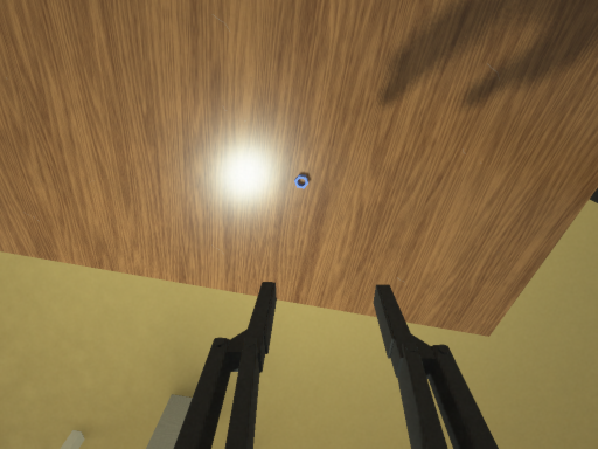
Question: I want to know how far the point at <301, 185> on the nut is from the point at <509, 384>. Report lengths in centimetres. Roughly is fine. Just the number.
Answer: 210

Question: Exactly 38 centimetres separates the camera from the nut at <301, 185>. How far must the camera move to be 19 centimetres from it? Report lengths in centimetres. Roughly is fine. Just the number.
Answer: 19

